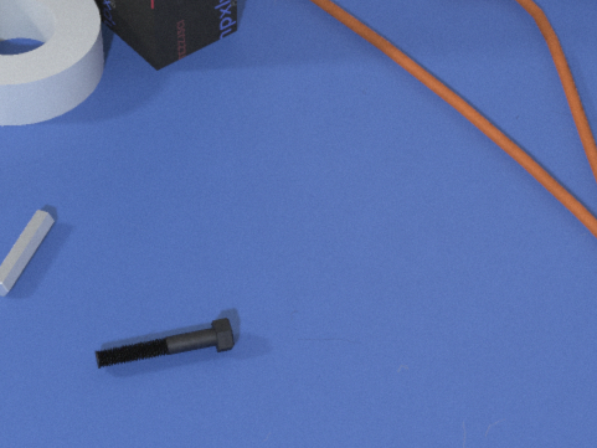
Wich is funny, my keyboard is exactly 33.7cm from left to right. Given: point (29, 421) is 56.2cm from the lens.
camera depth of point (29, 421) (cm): 56.2
